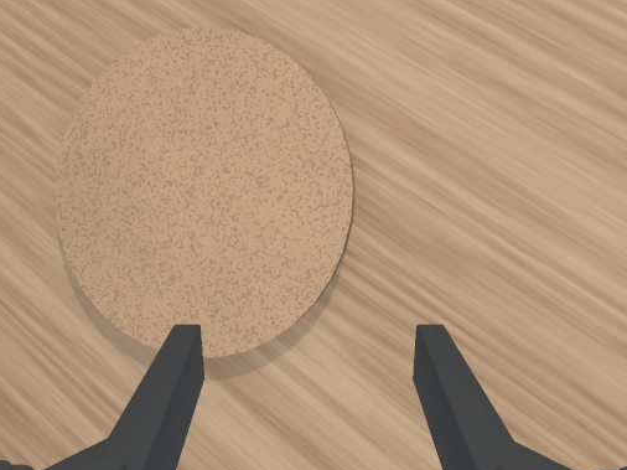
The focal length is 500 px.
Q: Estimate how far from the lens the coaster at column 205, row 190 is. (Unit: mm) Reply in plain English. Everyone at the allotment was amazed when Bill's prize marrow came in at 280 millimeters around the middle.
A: I'd say 152 millimeters.
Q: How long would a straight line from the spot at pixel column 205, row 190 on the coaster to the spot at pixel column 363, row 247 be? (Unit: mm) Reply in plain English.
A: Around 51 millimeters, point to point.
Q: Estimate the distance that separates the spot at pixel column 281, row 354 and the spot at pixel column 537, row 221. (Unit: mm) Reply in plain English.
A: I'd say 81 millimeters.
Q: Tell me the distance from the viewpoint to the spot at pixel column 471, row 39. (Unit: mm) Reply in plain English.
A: Close to 135 millimeters.
